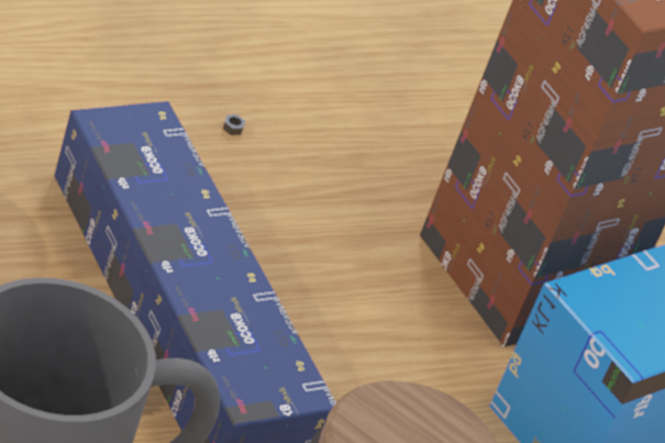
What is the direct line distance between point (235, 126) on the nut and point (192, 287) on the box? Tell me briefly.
That's roughly 162 millimeters.

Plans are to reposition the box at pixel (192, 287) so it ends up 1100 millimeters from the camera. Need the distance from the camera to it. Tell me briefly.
About 1050 millimeters from the camera.

